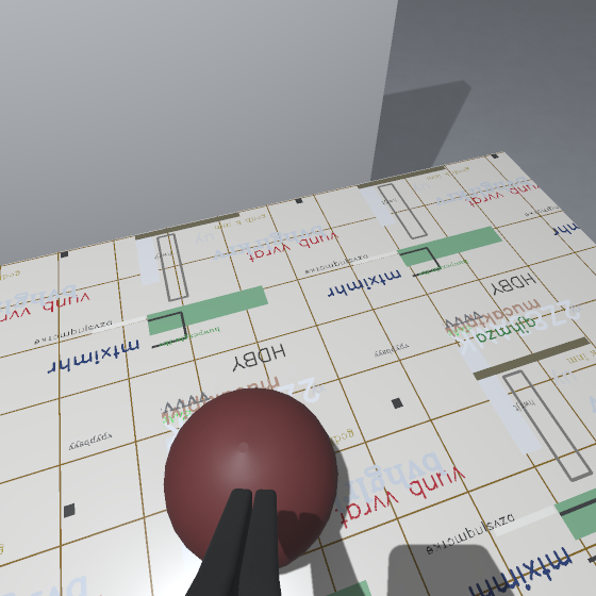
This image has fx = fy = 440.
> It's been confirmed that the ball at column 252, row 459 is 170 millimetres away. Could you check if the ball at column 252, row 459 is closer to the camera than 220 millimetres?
Yes.
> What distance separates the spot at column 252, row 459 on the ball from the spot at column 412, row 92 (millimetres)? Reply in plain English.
2032 millimetres
